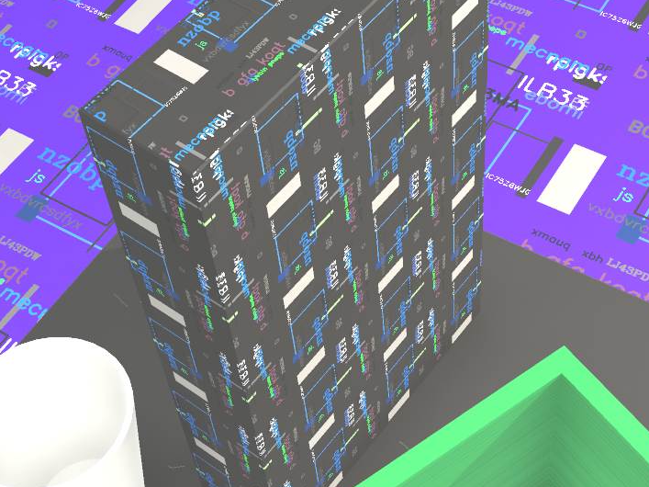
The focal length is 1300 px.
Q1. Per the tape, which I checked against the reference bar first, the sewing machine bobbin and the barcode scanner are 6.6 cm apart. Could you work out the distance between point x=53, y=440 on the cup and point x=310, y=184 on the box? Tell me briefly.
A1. Around 25.8 cm.

